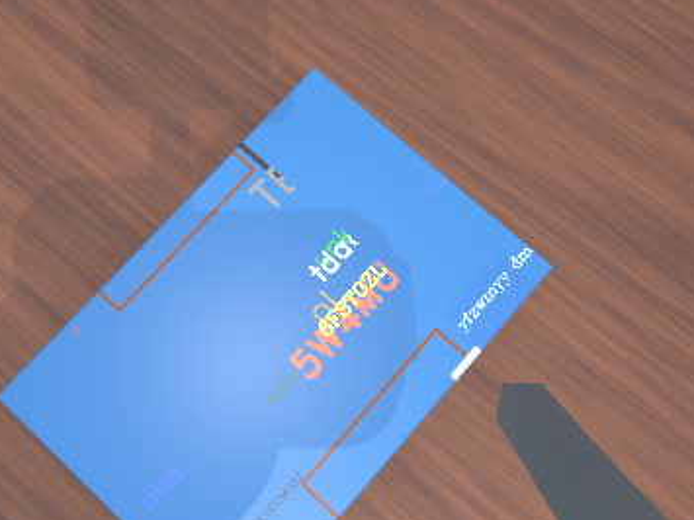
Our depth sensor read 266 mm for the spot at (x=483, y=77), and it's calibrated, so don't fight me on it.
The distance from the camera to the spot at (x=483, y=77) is 266 mm.
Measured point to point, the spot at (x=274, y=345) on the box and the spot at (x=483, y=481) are 109 mm apart.
